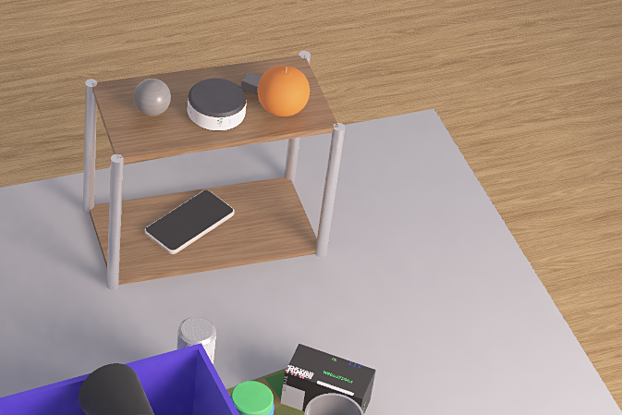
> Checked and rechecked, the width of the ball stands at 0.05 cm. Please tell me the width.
That 0.05 cm doesn't fit this picture. I'd estimate 0.05 metres.
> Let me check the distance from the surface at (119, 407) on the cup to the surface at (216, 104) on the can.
0.51 metres
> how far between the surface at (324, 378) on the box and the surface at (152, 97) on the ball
0.47 metres
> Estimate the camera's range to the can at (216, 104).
2.68 metres
